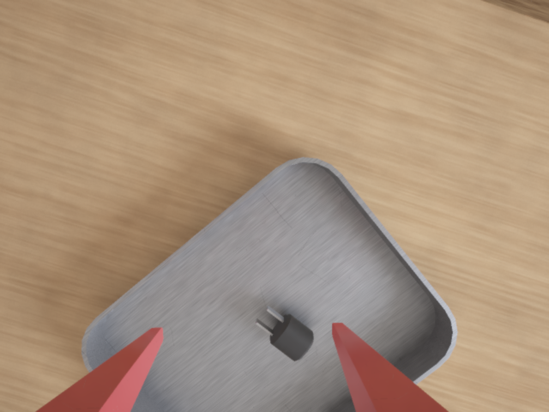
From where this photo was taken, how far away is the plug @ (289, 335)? Approx. 237 millimetres
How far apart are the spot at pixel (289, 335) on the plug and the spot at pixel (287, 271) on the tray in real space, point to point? Approx. 45 millimetres
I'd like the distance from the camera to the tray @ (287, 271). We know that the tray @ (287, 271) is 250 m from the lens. Roughly 254 millimetres. The 250 m figure must have the wrong number or unit.
